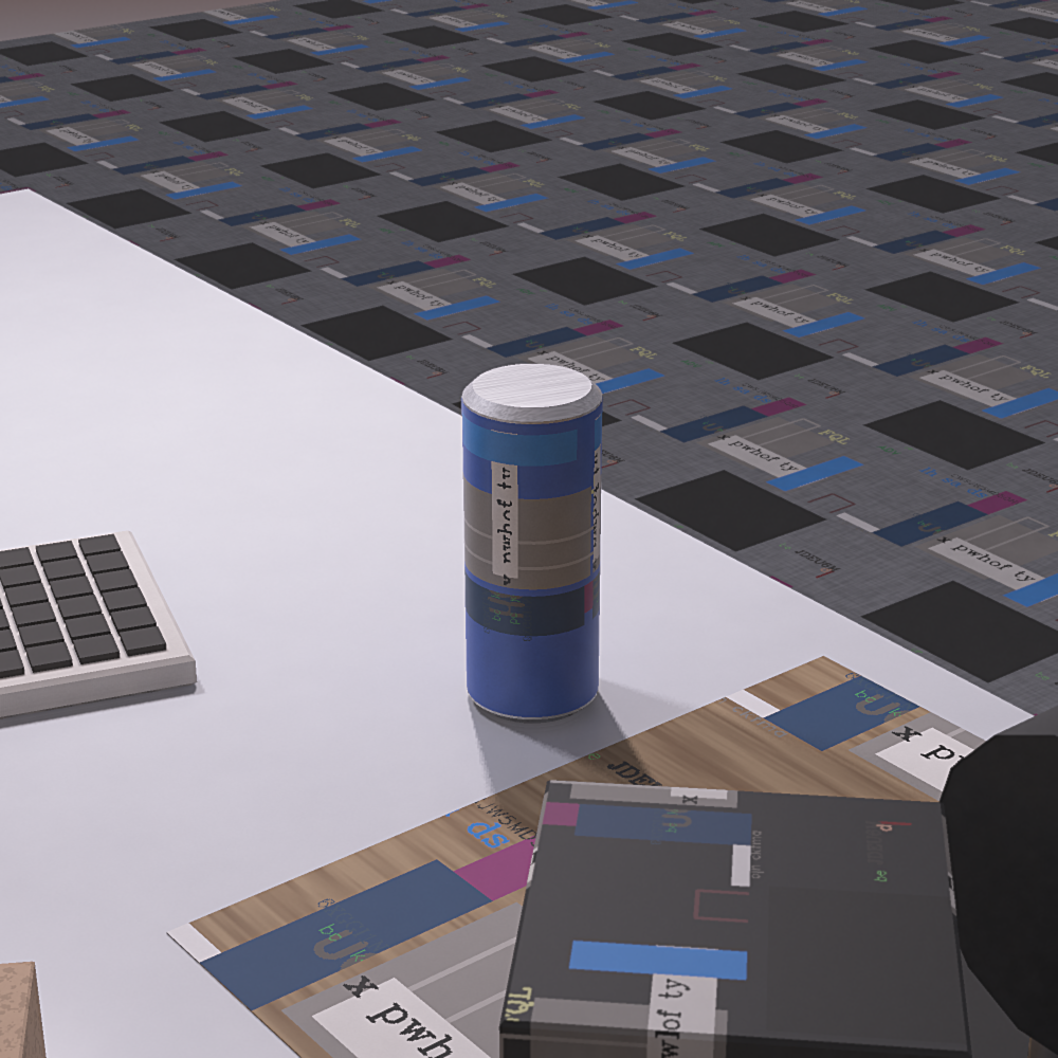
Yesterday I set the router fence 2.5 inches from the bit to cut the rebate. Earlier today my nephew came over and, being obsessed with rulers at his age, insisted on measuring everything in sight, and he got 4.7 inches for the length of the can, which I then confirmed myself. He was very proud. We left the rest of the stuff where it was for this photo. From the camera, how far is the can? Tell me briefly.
Depth: 27.6 inches.

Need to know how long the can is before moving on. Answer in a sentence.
It's 4.7 inches long.

